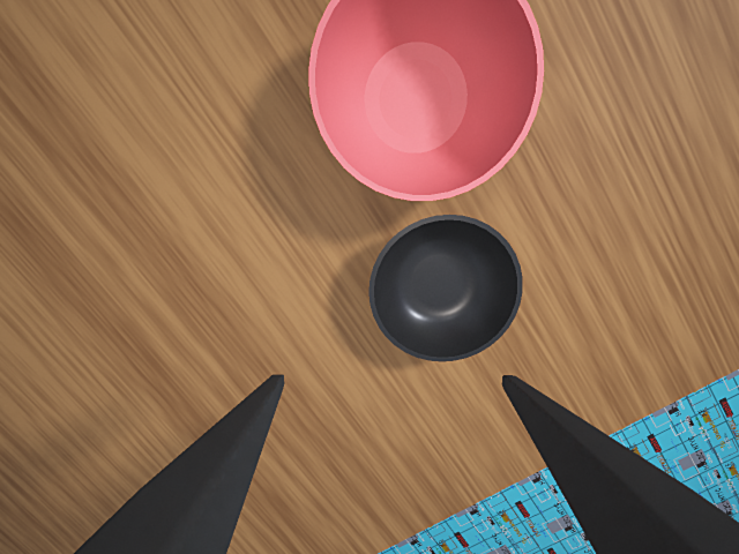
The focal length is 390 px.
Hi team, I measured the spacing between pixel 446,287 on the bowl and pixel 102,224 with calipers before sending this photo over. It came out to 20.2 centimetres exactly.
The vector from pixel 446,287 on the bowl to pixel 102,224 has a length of 20.2 centimetres.
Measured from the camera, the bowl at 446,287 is 22.6 centimetres away.
